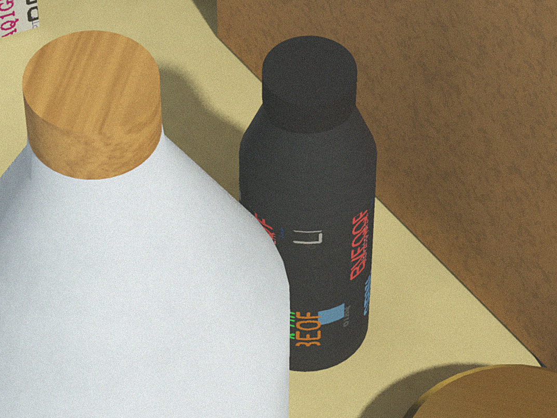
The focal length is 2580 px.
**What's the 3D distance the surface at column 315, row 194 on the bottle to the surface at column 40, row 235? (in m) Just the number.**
0.256

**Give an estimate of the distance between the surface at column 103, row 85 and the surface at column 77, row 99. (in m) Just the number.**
0.007

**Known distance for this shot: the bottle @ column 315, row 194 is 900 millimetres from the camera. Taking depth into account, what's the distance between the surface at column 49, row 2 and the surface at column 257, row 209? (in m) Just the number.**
0.224

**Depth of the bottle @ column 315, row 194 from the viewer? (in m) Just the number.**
0.9

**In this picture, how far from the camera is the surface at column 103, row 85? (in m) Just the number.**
0.612

